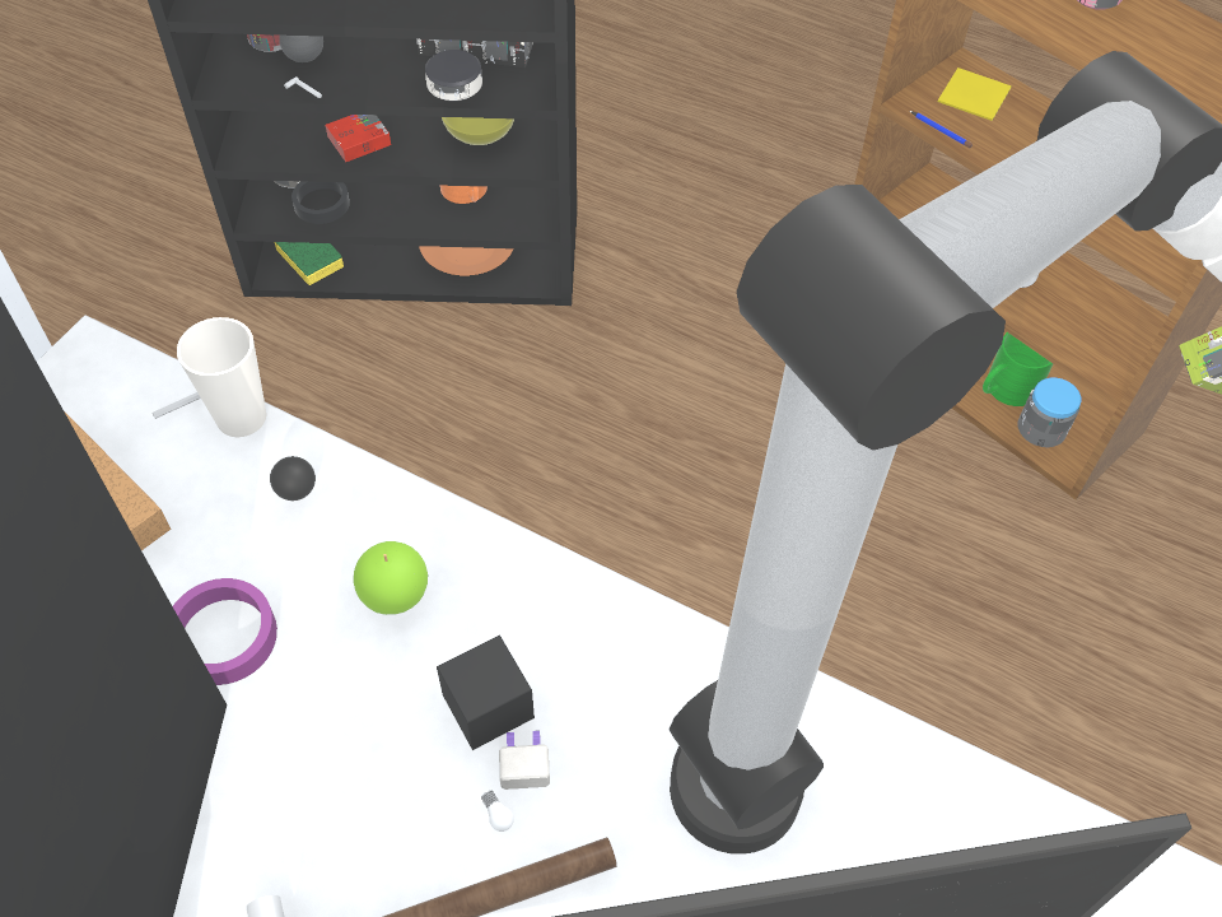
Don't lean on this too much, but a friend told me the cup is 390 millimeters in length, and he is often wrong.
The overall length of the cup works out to 119 millimeters.
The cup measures 62 millimeters across.
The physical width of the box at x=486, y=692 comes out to 66 millimeters.
